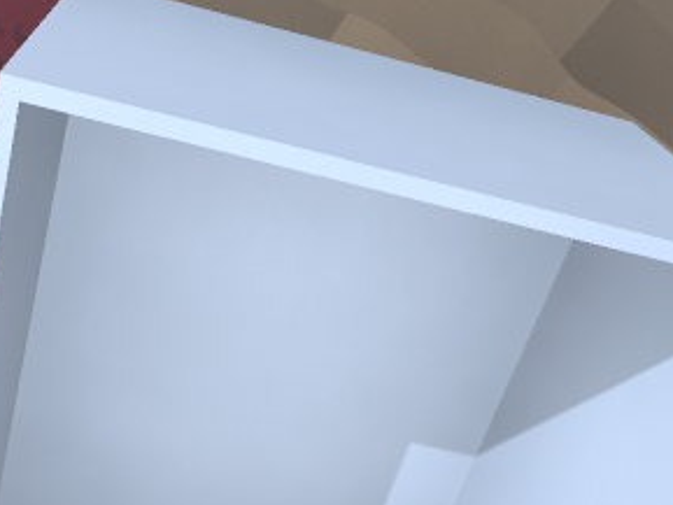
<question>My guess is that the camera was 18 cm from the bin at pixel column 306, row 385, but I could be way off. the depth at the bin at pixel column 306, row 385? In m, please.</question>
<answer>0.194 m</answer>
